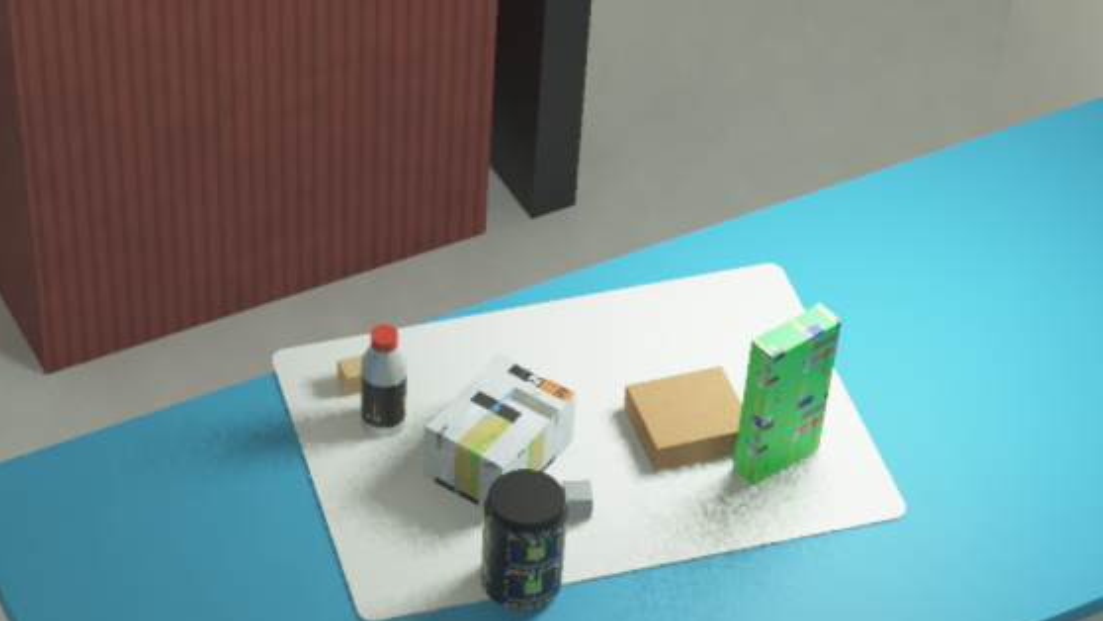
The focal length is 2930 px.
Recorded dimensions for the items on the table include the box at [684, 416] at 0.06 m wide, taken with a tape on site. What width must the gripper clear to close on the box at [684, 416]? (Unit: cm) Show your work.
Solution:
Physical size ≈ 6.0 cm (given)
Answer: 6.0 cm
